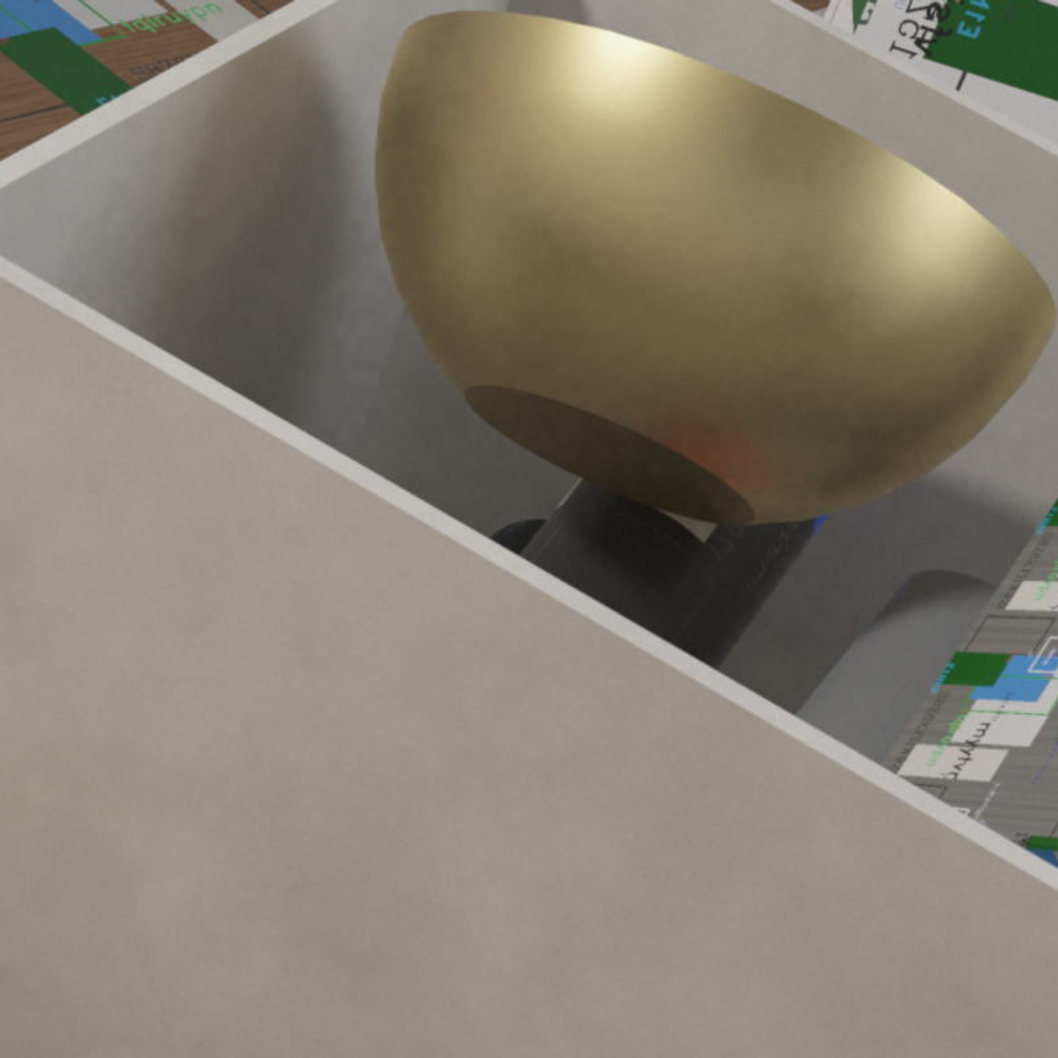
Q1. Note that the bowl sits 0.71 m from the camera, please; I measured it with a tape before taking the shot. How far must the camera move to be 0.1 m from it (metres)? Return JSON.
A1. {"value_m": 0.61}

